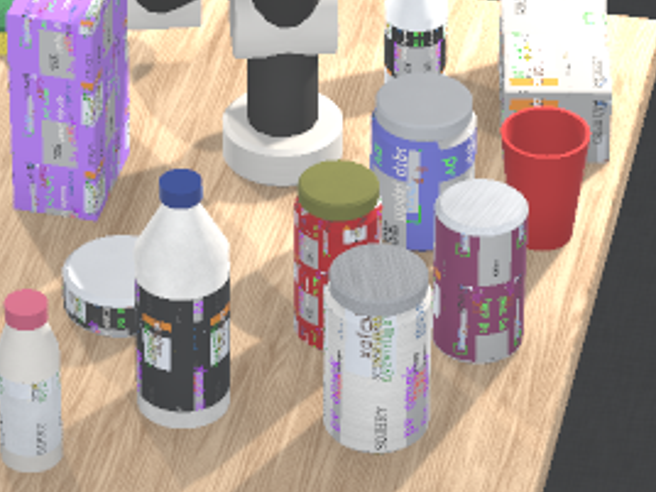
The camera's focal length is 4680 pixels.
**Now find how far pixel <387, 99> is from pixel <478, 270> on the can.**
0.18 m

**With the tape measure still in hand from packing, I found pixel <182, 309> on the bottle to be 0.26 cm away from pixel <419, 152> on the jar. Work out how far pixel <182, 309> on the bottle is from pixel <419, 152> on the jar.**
I think there's been a mix-up: it looks like 0.26 m, not 0.26 cm.

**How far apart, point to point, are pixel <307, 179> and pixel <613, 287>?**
1.33 m

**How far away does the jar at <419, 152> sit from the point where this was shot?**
3.41 m

